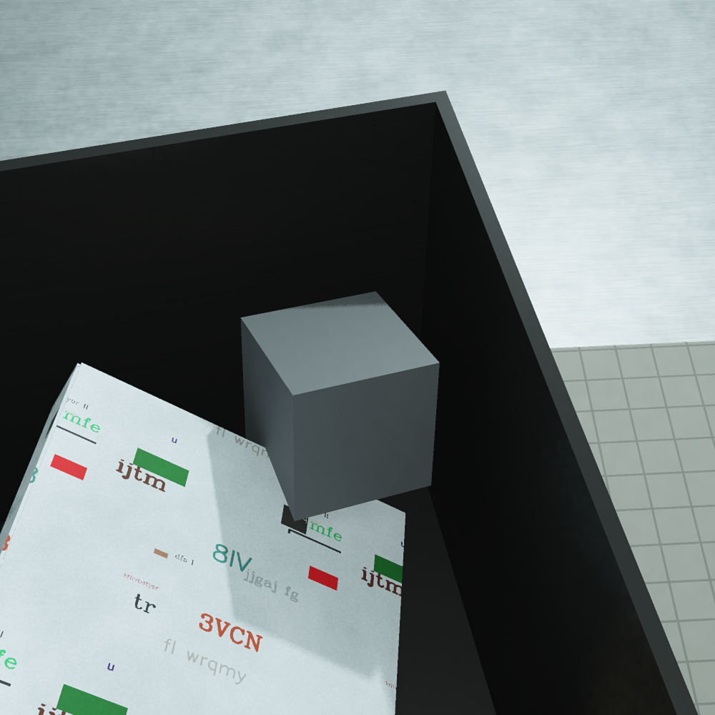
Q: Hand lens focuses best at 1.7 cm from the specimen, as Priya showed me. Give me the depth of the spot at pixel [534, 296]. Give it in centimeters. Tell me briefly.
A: Somewhere near 144 cm.
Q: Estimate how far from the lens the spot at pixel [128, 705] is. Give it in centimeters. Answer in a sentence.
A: It's 29 cm away.
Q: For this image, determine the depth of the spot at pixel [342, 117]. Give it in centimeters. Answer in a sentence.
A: It's roughly 39 cm from the lens.
